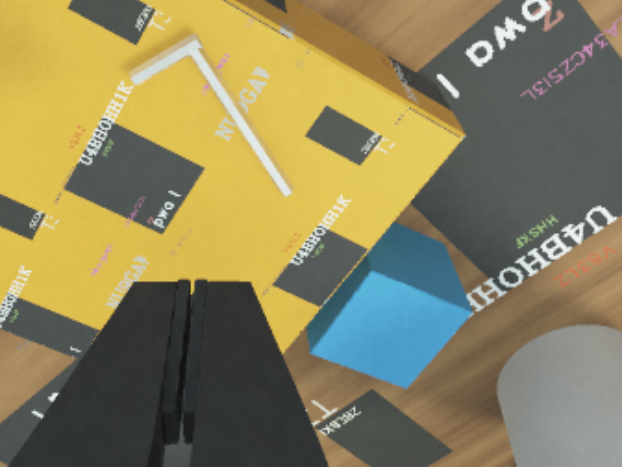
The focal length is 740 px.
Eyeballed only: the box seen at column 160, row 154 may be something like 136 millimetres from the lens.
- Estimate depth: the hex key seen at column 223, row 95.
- 154 millimetres
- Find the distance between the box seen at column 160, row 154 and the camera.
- 164 millimetres
